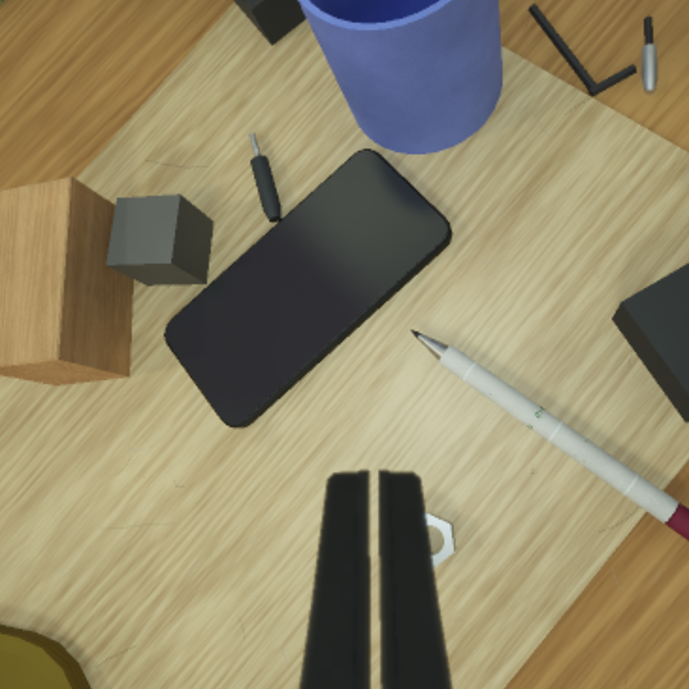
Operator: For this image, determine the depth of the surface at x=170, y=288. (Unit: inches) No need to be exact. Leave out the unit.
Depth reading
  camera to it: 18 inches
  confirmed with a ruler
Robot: 18
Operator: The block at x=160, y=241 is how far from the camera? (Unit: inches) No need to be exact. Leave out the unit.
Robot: 16
